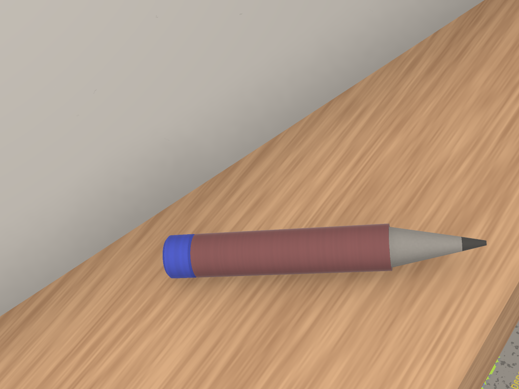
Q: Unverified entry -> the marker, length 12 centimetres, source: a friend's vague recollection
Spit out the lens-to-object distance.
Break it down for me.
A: Actual size ~ 10.5 cm
Opposite edges: (162, 255), (486, 243)
Size in the image = sqrt((486 - 162)**2 + (255 - 243)**2) = 324 px
Focal length ~ 710 px
Depth = focal length * actual size / size in the image = 710 * 10.5 / 324 = 23.0 cm
